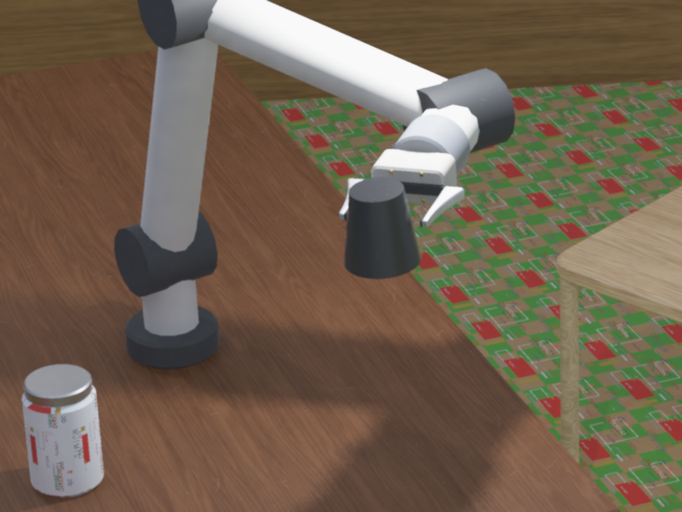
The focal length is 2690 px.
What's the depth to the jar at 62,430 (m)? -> 2.95
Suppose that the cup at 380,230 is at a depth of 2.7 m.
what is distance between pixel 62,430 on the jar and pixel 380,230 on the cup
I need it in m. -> 0.45
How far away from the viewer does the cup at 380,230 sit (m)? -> 2.7
